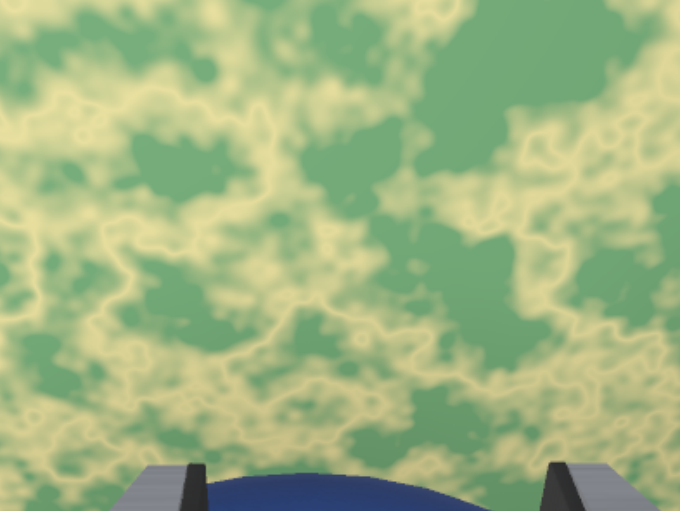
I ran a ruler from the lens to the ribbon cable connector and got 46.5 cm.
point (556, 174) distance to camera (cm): 13.6
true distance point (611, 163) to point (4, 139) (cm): 9.8
